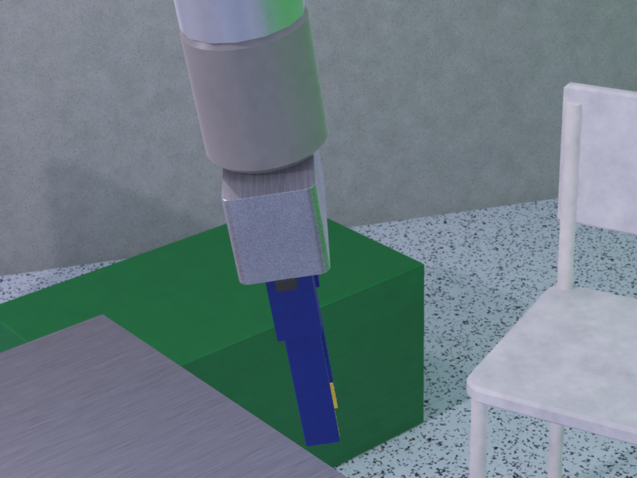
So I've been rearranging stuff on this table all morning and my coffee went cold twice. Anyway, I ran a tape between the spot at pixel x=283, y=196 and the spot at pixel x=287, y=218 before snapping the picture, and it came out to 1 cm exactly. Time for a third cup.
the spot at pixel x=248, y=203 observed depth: 55 cm
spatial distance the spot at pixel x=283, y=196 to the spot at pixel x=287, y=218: 1 cm
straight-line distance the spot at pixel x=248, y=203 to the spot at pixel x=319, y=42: 275 cm
